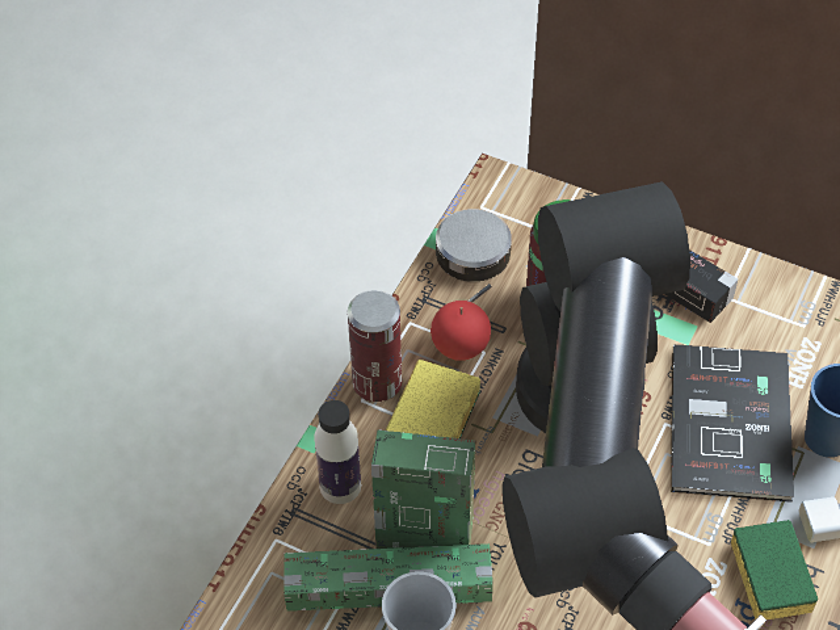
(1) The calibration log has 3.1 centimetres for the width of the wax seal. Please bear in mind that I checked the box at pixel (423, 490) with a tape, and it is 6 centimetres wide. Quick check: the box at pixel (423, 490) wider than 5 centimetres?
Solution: Yes
